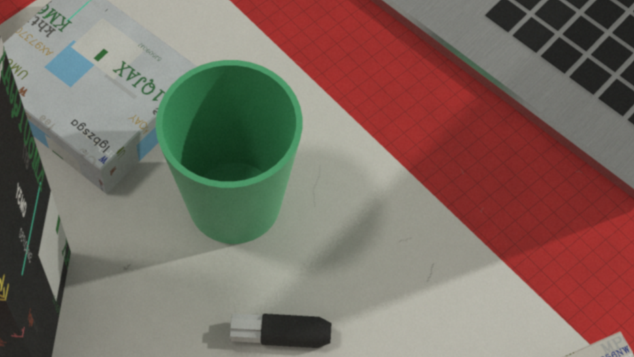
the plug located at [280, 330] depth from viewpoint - 656 millimeters
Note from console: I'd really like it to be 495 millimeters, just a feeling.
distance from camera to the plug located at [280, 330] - 656 millimeters
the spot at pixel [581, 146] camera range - 709 millimeters
